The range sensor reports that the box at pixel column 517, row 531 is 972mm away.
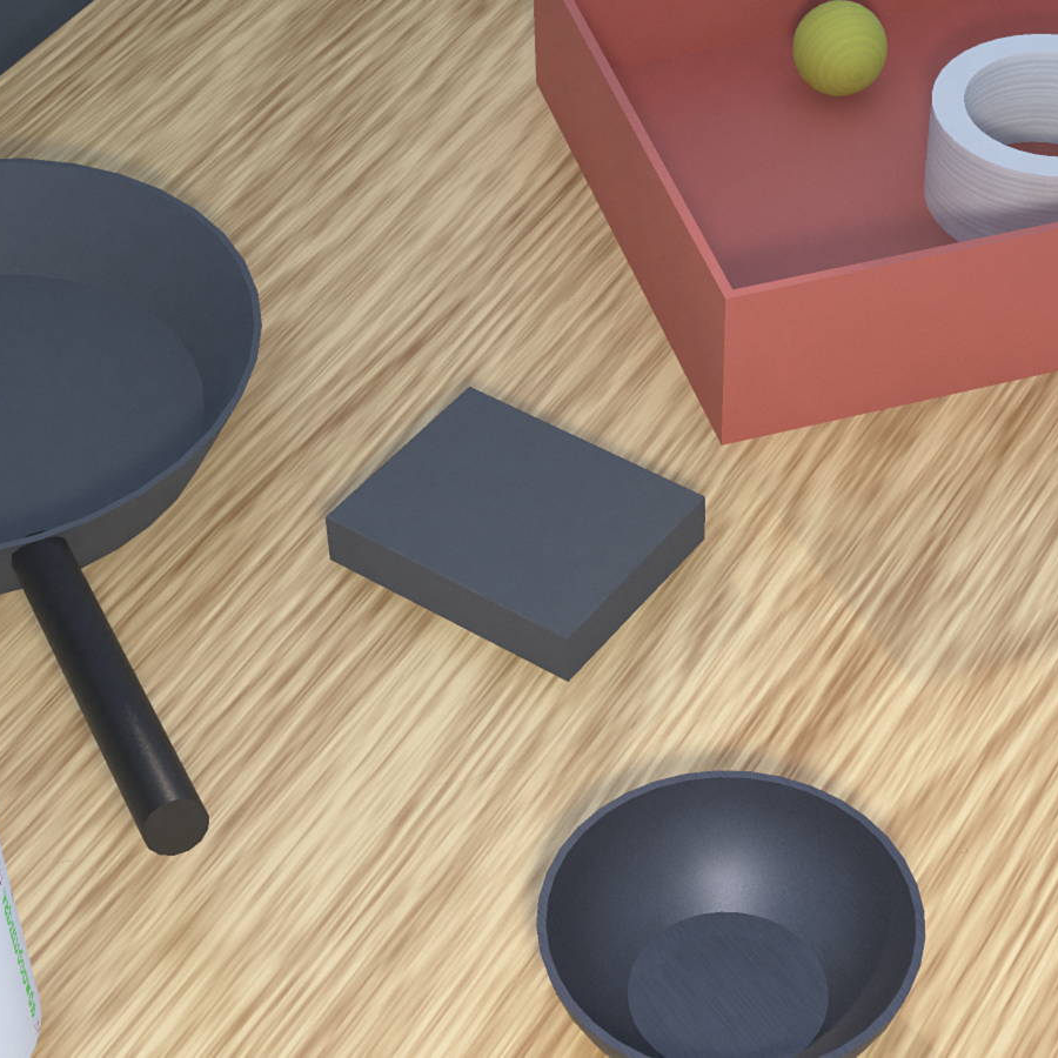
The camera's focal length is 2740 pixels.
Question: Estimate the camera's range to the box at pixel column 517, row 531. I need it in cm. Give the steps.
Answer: Depth = 97.2 cm (as stated)
No estimate is needed, so the answer is 97.2 cm.
